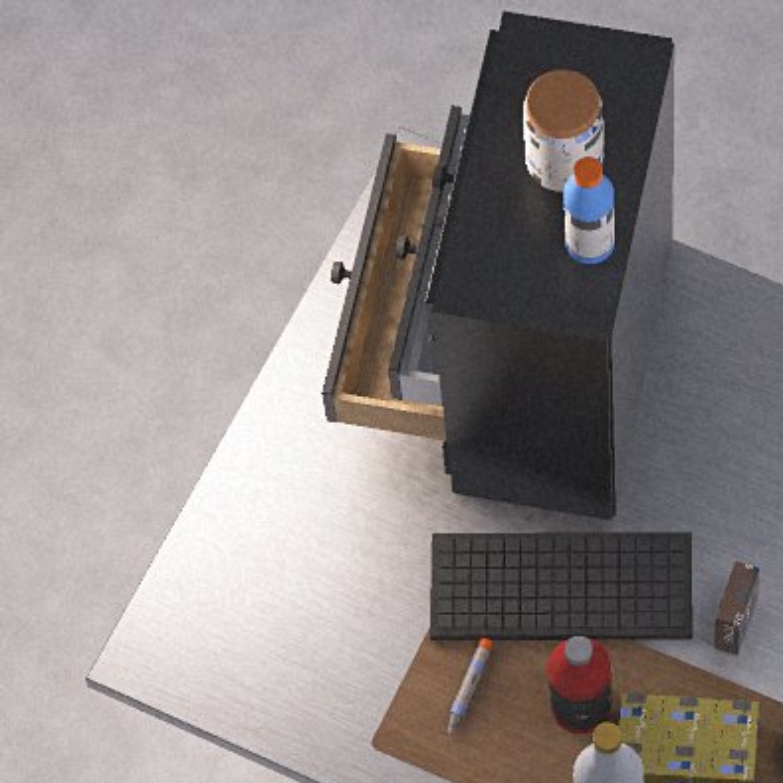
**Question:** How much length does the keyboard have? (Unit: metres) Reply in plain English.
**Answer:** 0.3 m or so.

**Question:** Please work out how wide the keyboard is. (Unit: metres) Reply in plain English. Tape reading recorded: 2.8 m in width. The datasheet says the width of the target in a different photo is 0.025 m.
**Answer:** About 0.13 m, going by the photo. Is 2.8 m a typo?

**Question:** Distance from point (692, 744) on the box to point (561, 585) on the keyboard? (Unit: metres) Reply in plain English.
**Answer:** 0.26 m or so.

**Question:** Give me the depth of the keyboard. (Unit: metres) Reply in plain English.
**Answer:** I'd say 4.4 m.

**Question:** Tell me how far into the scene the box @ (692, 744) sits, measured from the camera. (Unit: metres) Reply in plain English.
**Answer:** Roughly 4.28 m.

